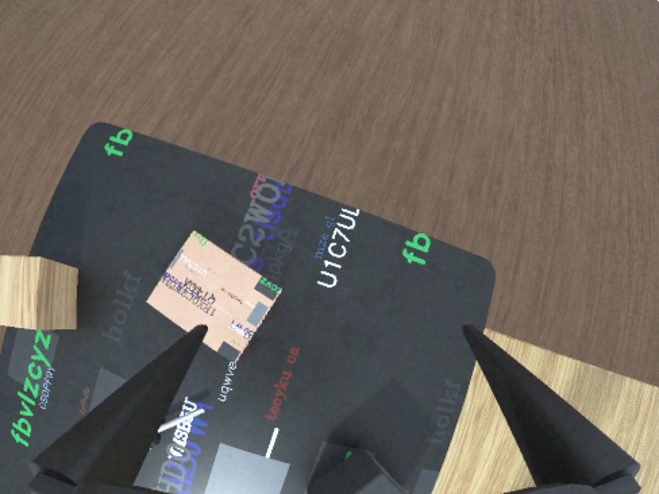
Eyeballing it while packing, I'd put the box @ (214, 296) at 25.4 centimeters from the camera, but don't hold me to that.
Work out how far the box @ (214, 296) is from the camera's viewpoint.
25 centimeters.
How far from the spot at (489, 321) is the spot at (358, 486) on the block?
105.5 centimeters.
